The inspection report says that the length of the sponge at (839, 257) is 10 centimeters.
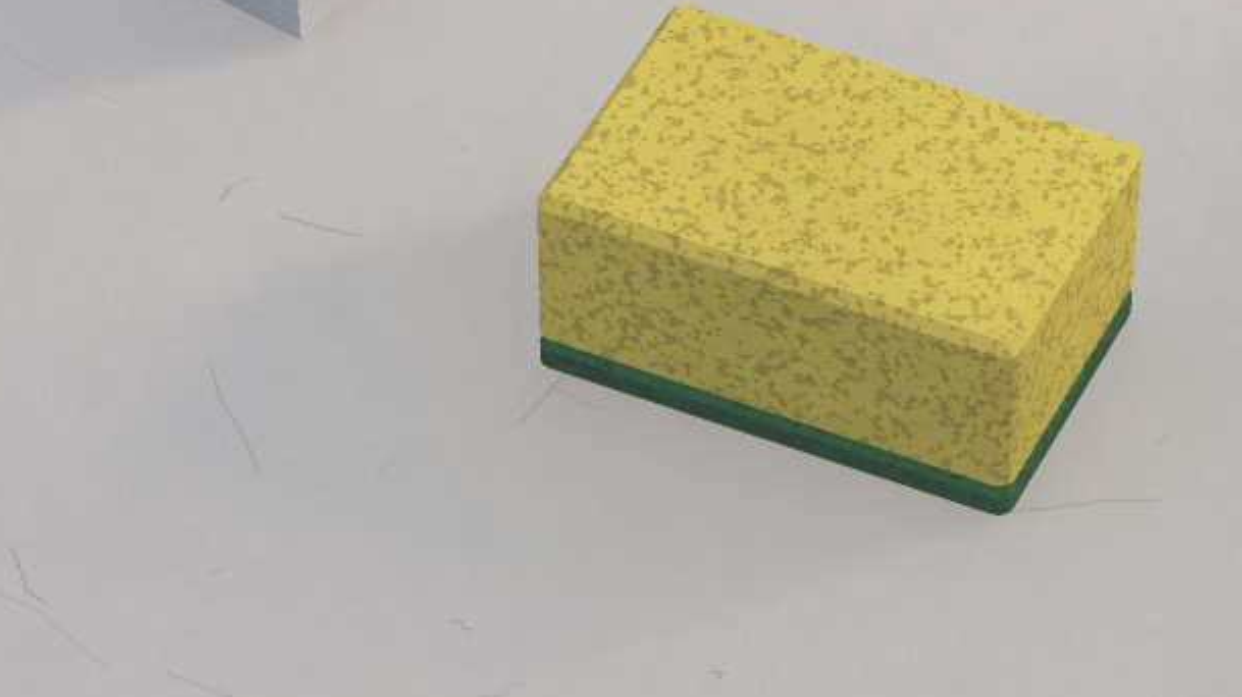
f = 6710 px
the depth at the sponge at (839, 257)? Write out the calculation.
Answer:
Real size ≈ 10.0 cm (as stated)
Edge pixels: (562, 164), (1110, 345)
Size in the image = √((1110 - 562)² + (345 - 164)²) = 577 px
Depth = focal length × real size / size in the image = 6710 × 10.0 / 577 = 116.3 cm
